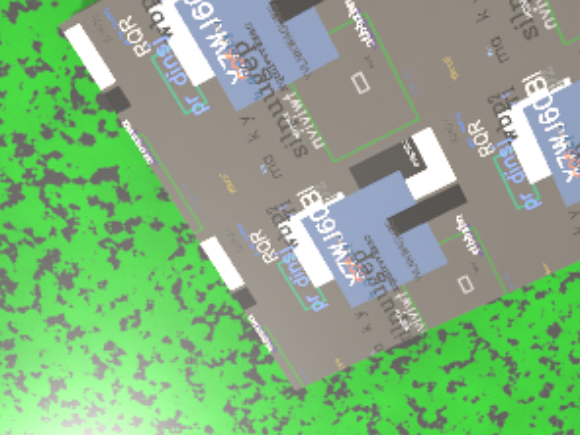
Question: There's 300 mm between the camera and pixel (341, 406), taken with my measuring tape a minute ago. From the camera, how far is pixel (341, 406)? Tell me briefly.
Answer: The camera depth at pixel (341, 406) is 300 mm.

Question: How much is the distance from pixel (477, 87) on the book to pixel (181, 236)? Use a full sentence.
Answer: The straight-line distance between pixel (477, 87) on the book and pixel (181, 236) is 100 mm.

